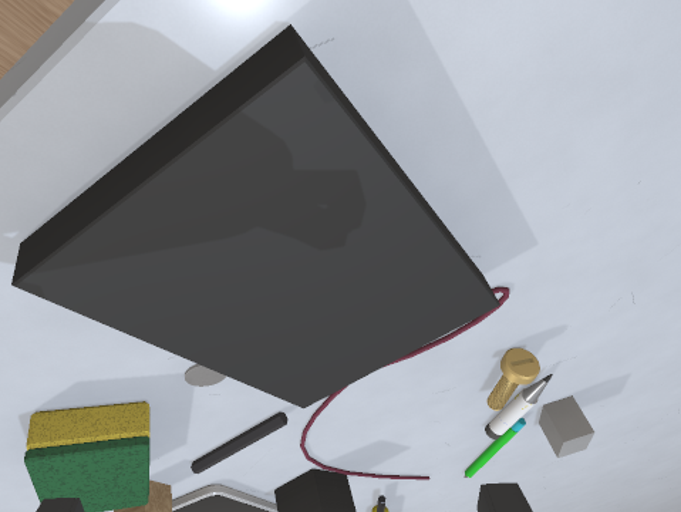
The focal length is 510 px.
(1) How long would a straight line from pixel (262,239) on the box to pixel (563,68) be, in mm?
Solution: about 121 mm
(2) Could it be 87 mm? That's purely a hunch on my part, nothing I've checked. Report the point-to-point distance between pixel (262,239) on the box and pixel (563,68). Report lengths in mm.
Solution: about 121 mm
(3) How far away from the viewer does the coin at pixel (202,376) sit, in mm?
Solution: about 269 mm
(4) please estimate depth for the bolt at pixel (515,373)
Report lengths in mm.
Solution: about 331 mm
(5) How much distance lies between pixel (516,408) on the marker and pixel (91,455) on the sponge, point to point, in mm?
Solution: about 302 mm
